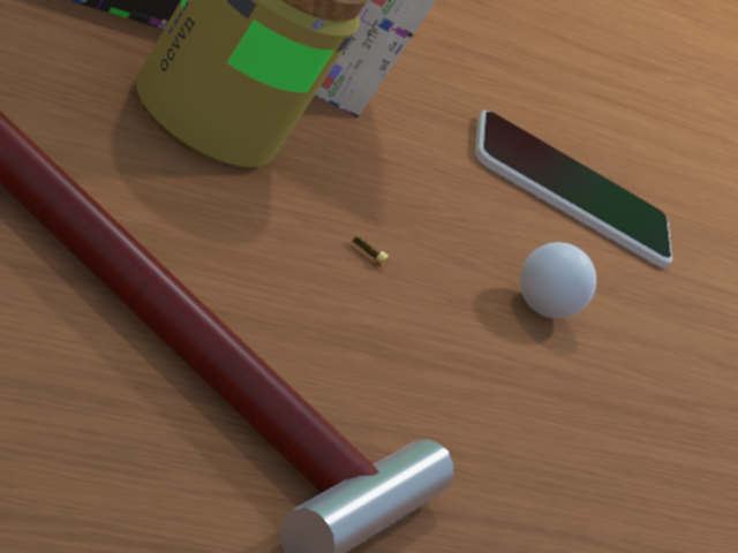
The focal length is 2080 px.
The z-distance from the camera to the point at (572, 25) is 1582mm.
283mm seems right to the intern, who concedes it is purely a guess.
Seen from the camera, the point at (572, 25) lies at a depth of 1582mm.
